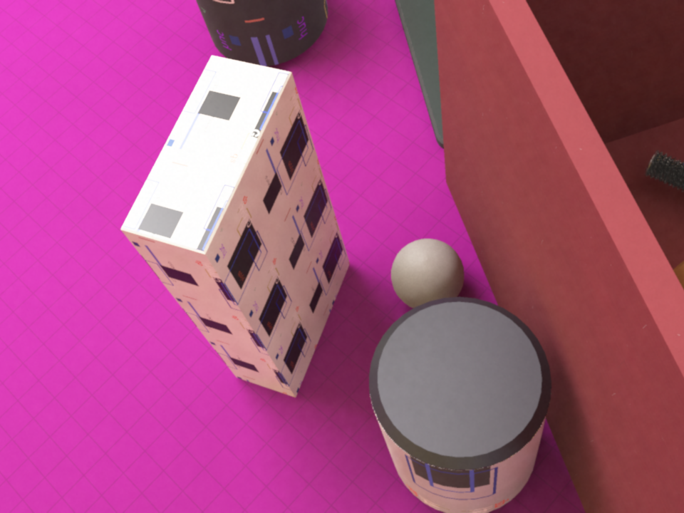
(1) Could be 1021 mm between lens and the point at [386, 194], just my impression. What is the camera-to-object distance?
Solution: 521 mm
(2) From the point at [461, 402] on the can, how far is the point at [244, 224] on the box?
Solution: 112 mm
